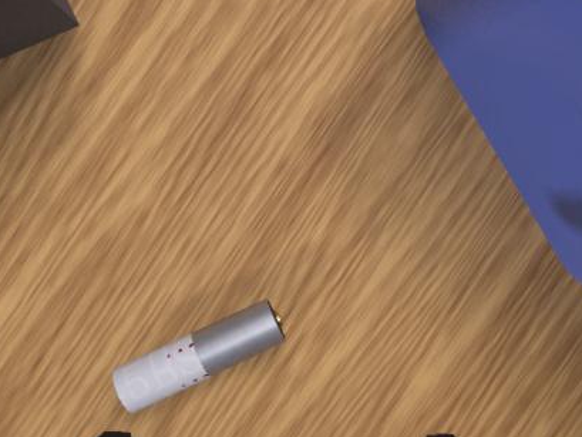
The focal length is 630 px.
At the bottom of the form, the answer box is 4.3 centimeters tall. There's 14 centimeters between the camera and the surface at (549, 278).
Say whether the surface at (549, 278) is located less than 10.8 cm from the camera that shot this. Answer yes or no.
No.
